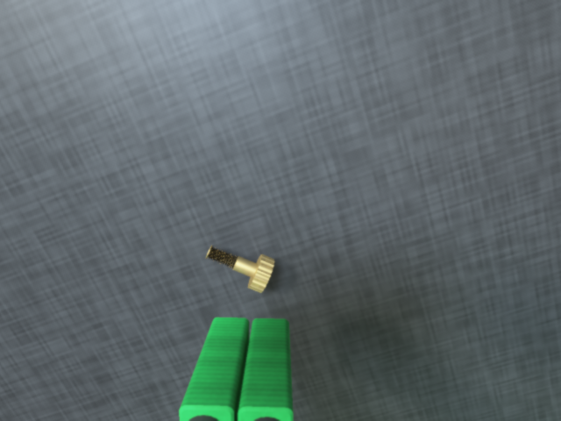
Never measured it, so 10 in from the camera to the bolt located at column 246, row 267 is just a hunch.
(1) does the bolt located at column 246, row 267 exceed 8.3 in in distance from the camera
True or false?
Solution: false
